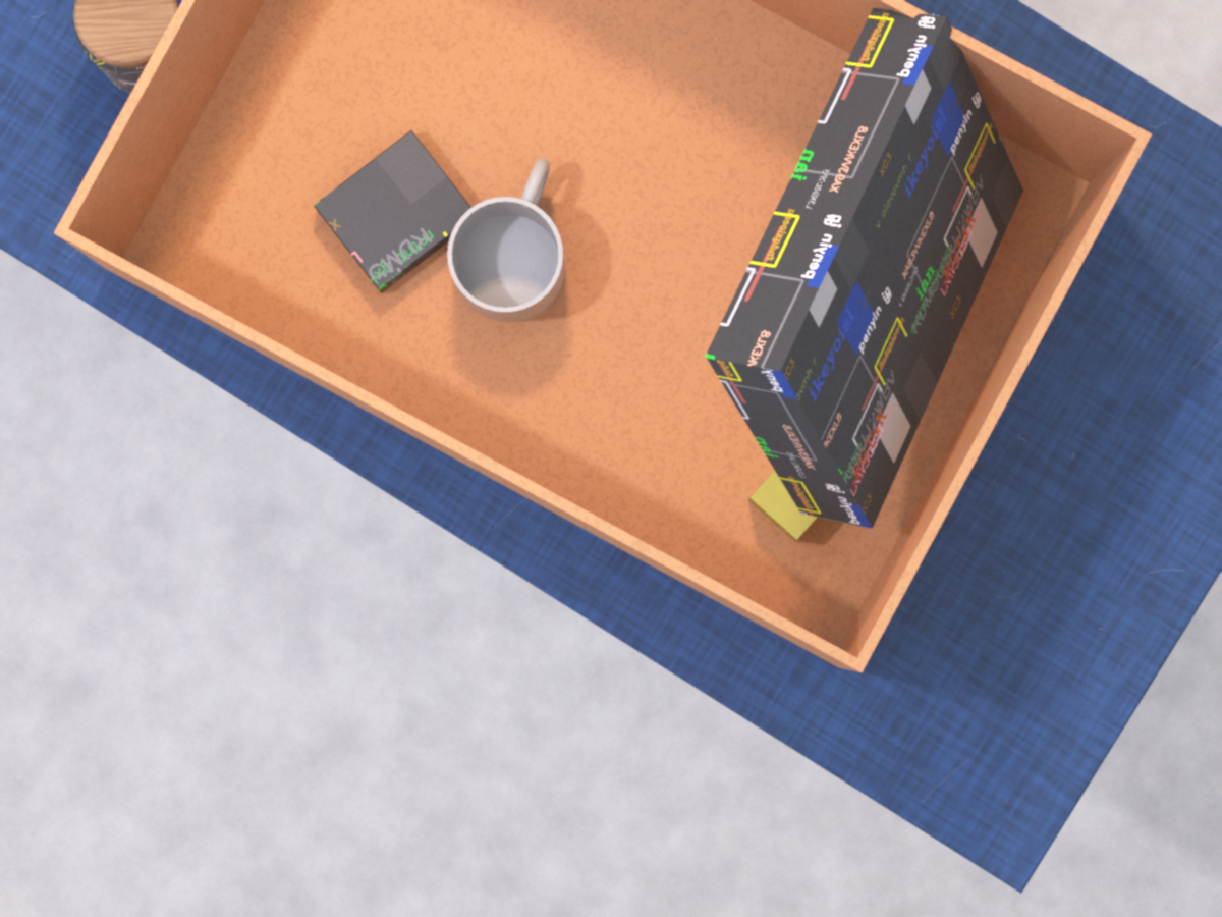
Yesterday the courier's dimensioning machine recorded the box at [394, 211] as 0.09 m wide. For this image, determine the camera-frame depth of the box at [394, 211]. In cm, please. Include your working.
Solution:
Physical span ≈ 9.0 cm (given)
Edges: (347, 249), (445, 173)
Span in pixels = √((445 - 347)² + (249 - 173)²) = 124 px
Focal length ≈ 3270 px
Depth = focal length × physical span / span in pixels = 3270 × 9.0 / 124 = 237.3 cm
